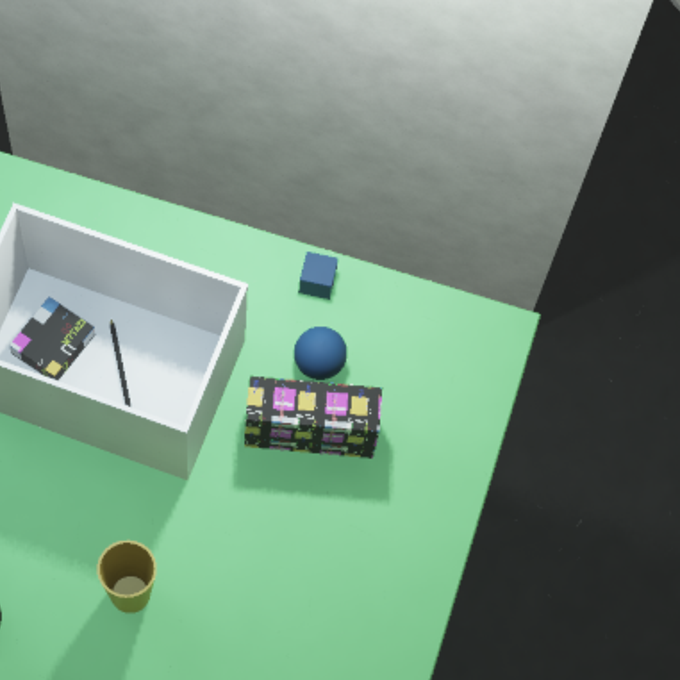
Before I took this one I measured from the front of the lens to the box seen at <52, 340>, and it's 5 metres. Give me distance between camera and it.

5 metres

